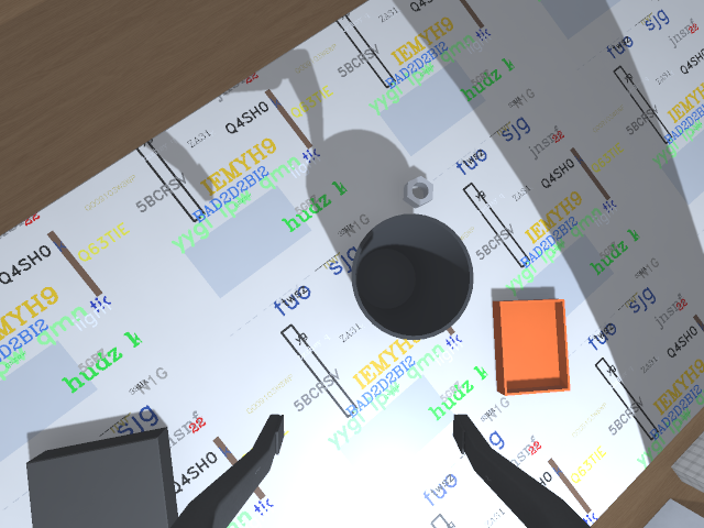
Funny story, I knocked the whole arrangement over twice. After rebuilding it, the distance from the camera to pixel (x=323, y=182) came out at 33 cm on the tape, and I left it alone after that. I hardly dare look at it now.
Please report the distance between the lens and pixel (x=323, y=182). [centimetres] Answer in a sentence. The depth at pixel (x=323, y=182) is 33 cm.
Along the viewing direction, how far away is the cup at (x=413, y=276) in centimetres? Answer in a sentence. Along the camera's viewing axis, the cup at (x=413, y=276) is 33.2 cm out.
